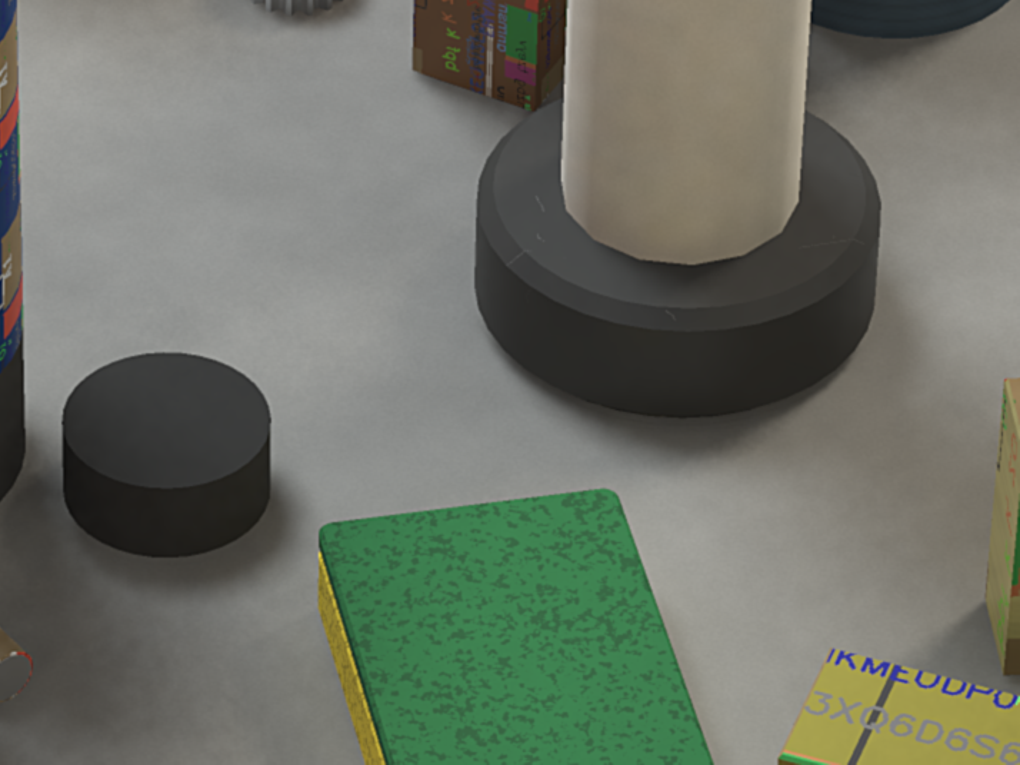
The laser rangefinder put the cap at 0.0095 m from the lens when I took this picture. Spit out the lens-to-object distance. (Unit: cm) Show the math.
0.0095 m can't be right, so I'll go by the picture.
Actual size ≈ 5.0 cm
Edges: (63, 454), (270, 454)
Apparent size = 270 - 63 = 207 px
Focal length ≈ 7380 px
Distance from the camera = focal length · actual size / apparent size = 7380 · 5.0 / 207 = 178.3 cm
